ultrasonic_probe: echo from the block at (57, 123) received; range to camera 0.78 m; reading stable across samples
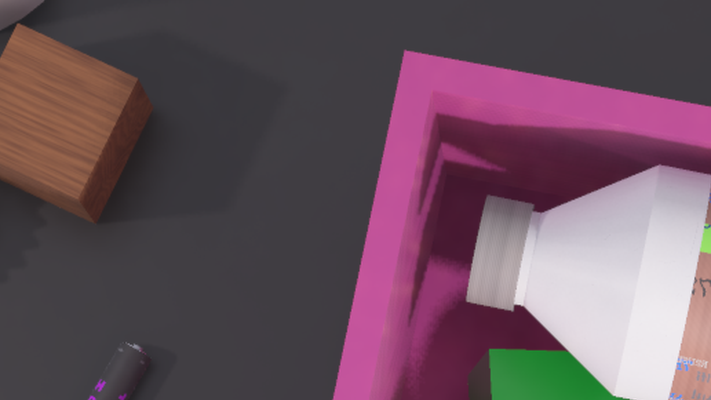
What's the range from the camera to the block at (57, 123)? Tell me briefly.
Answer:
Seen from the camera, the block at (57, 123) lies at a depth of 0.78 m.
